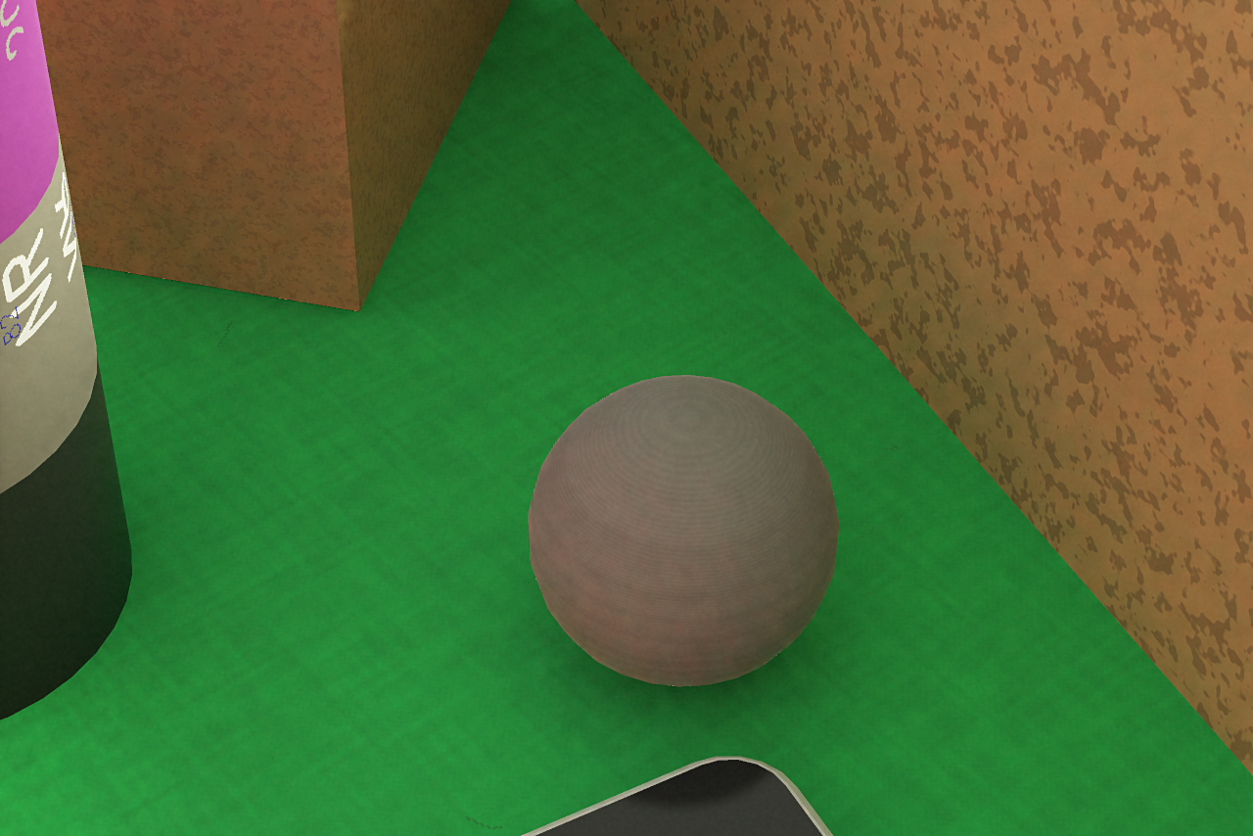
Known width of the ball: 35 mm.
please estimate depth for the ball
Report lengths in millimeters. about 264 mm
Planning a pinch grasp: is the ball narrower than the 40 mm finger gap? yes
